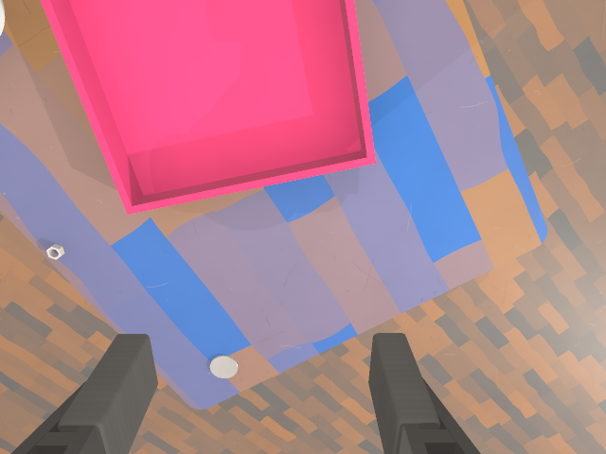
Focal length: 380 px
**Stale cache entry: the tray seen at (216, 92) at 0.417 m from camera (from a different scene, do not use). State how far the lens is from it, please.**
The depth at the tray seen at (216, 92) is 0.249 m.

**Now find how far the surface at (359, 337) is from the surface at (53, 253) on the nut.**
Measured point to point, the surface at (53, 253) on the nut and the surface at (359, 337) are 0.252 m apart.

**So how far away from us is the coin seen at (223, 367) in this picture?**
The coin seen at (223, 367) sits 0.335 m from the camera.

